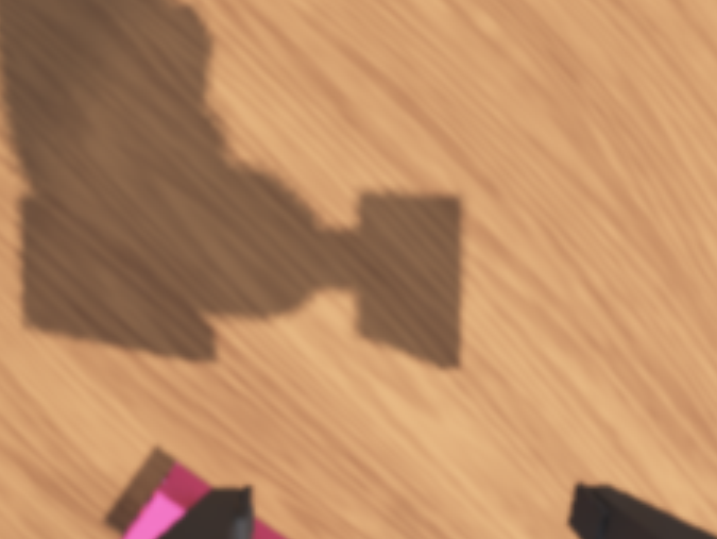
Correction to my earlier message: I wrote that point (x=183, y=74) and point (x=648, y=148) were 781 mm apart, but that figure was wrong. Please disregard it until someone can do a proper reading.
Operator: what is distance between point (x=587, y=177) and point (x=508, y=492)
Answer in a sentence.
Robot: The vector from point (x=587, y=177) to point (x=508, y=492) has a length of 115 mm.
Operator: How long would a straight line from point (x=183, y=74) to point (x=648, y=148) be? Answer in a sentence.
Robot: Point (x=183, y=74) and point (x=648, y=148) are 161 mm apart.
